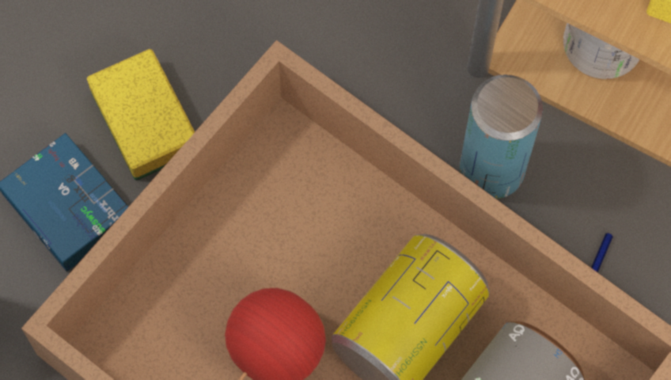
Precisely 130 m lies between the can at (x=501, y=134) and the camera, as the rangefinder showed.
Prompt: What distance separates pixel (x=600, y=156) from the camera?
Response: Around 144 centimetres.

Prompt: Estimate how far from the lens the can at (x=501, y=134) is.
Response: That 130 m doesn't fit this picture. I'd estimate 130 centimetres.

